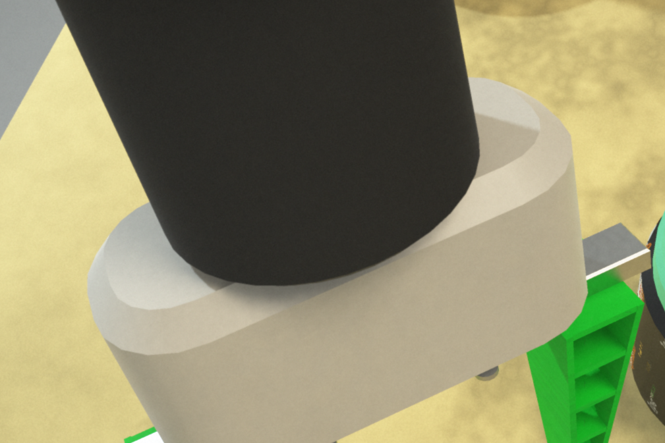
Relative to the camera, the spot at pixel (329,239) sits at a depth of 0.142 m.
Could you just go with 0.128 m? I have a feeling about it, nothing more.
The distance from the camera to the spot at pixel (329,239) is 0.142 m.
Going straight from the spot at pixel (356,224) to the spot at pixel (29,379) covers 0.355 m.
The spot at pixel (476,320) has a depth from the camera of 0.173 m.
